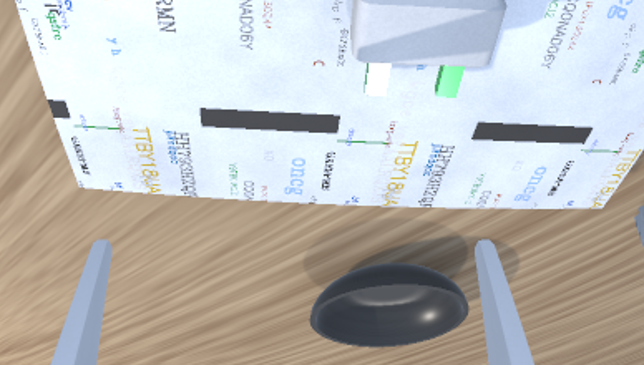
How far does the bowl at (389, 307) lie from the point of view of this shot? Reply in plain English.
The camera is separated from the bowl at (389, 307) by 34.5 cm.
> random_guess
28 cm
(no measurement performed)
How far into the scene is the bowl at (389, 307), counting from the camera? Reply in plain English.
The range from the camera to the bowl at (389, 307) is 34.5 cm.
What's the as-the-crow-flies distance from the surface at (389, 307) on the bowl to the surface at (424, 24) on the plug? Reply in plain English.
Measured in 3D, the distance from the surface at (389, 307) on the bowl to the surface at (424, 24) on the plug is 23.4 cm.
